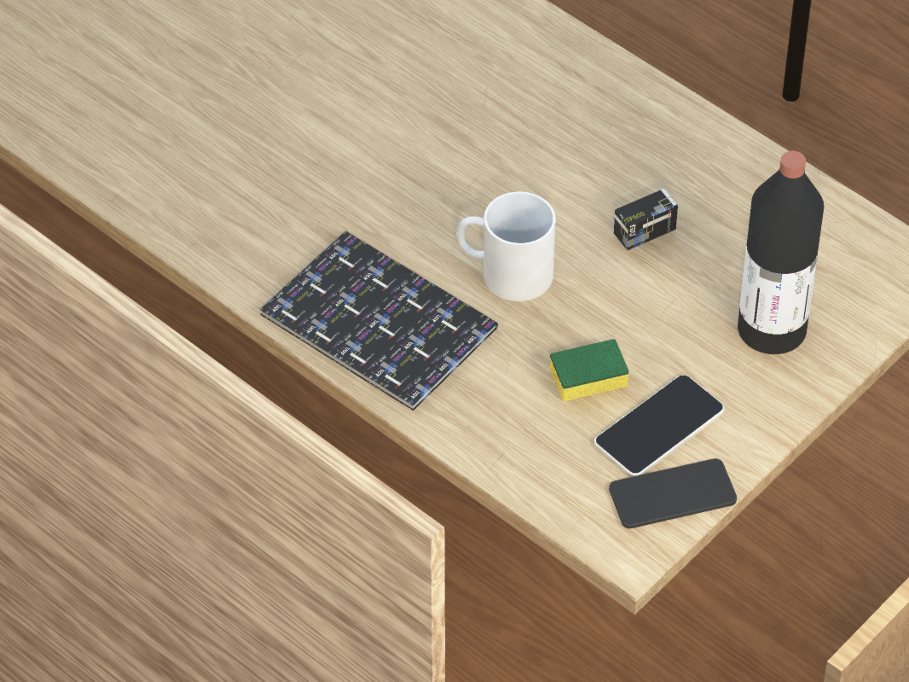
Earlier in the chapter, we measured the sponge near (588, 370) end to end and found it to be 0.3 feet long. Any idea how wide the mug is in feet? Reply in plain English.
0.4 feet wide.

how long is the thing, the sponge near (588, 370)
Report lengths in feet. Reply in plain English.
0.3 feet end to end.

